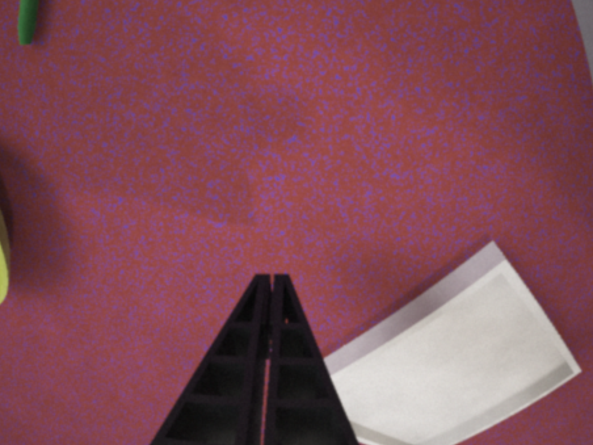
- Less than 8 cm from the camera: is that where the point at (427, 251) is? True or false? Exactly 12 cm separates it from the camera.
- false
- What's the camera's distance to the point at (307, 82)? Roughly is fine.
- 9 cm
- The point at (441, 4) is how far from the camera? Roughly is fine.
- 8 cm
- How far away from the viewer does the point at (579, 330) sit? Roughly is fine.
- 15 cm
